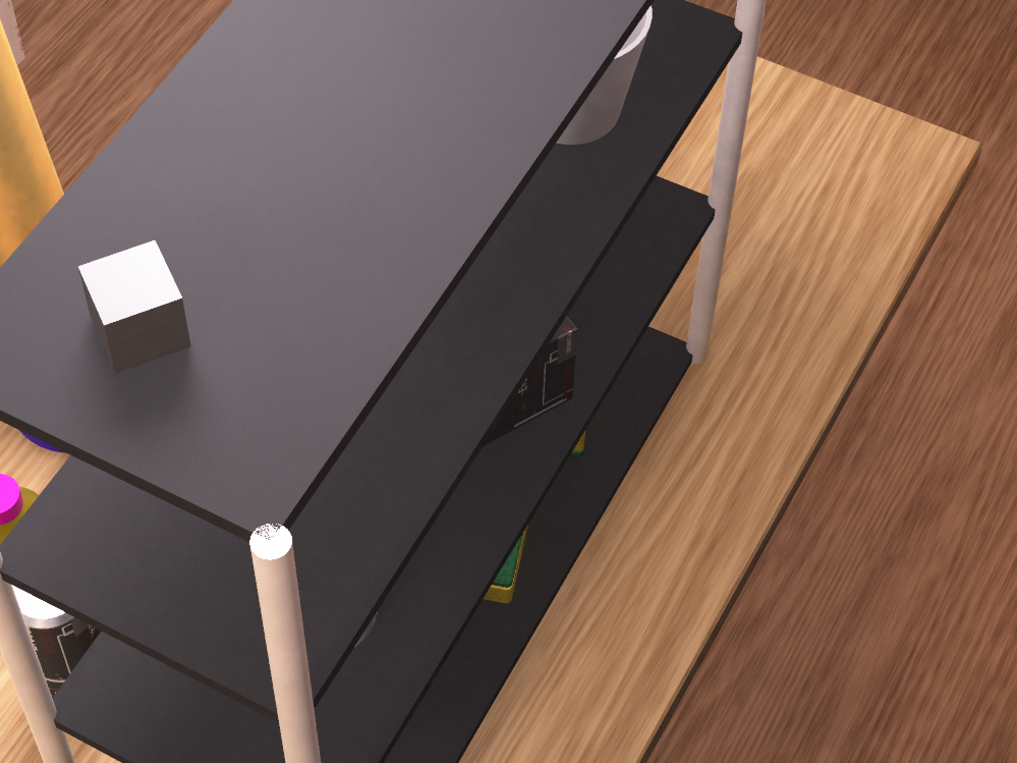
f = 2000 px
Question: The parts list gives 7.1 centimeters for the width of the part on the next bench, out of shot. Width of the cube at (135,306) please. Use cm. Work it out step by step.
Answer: Depth ≈ 81.5 cm
Edge pixels: (93, 321), (178, 290)
Span in pixels = √((178 - 93)² + (321 - 290)²) = 90 px
True span = depth × span in pixels / focal length = 81.5 × 90 / 2000 = 3.7 cm
